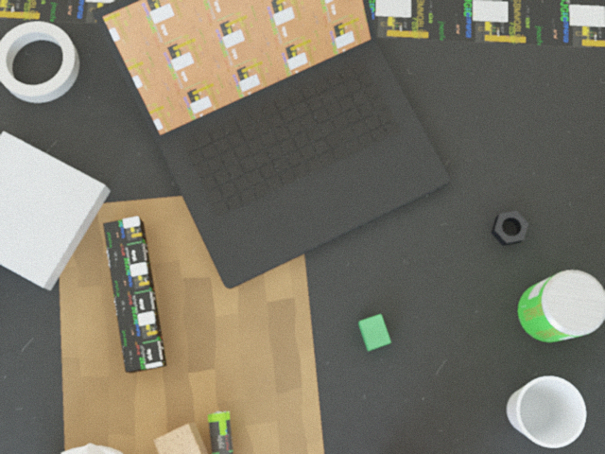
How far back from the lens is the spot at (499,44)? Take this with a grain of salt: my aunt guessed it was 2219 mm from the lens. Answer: The spot at (499,44) has a depth from the camera of 1088 mm.
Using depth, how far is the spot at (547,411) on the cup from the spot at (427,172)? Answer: The vector from the spot at (547,411) on the cup to the spot at (427,172) has a length of 332 mm.
